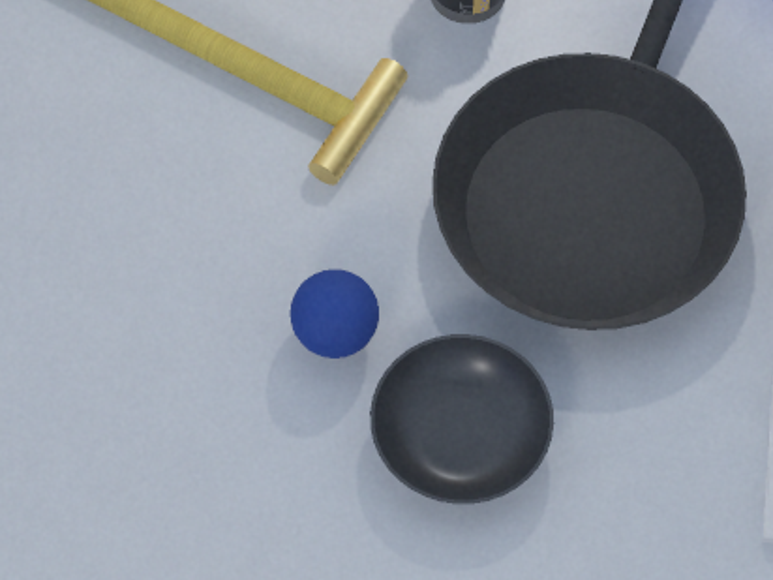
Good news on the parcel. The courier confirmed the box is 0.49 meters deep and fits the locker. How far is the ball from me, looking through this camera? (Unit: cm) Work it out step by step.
True size ≈ 6.4 cm
Endpoints: (291, 313), (378, 313)
Size in pixels = 378 - 291 = 87 px
Focal length ≈ 2490 px
Depth = focal length * true size / size in pixels = 2490 * 6.4 / 87 = 183.2 cm
